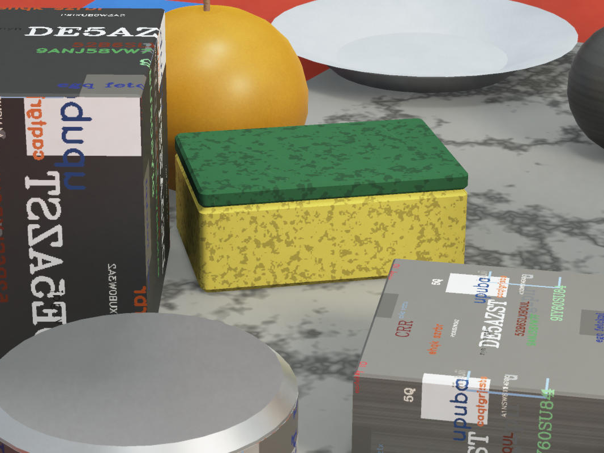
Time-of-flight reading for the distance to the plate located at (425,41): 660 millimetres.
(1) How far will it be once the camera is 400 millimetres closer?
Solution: 260 millimetres
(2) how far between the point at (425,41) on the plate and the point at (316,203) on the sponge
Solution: 221 millimetres
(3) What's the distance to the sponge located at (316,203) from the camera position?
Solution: 452 millimetres
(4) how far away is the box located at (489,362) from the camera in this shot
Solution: 371 millimetres
